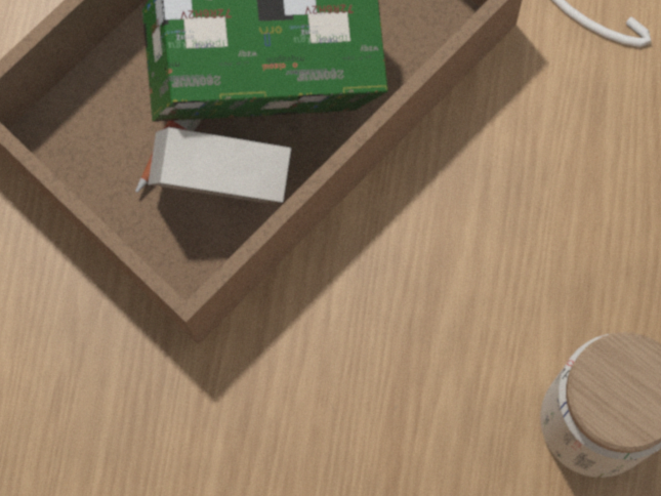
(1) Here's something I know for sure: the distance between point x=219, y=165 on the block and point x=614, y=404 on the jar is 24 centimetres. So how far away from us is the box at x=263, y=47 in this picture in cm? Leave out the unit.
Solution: 83.3
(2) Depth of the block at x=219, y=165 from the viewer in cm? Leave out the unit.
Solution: 84.5
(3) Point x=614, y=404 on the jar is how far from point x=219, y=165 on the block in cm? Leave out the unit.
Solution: 24
